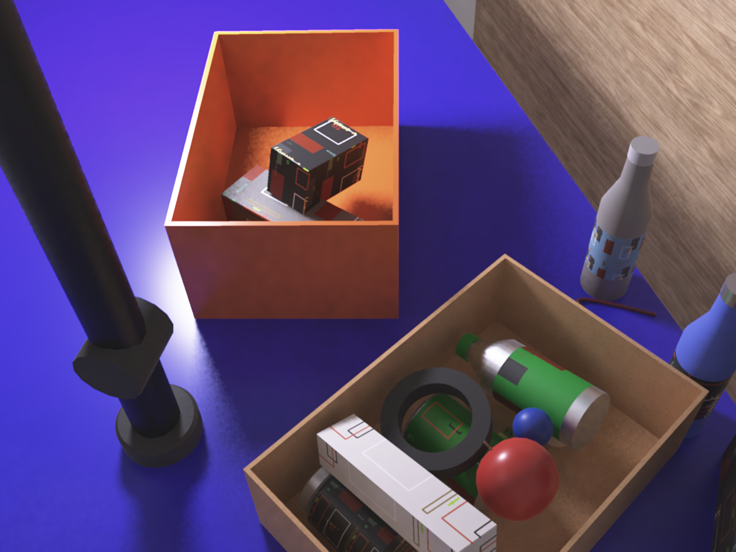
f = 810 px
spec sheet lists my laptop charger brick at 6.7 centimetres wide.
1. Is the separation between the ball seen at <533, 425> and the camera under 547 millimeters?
no
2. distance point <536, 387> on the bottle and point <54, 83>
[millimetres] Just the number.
986
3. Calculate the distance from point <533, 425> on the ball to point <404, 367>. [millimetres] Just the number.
161
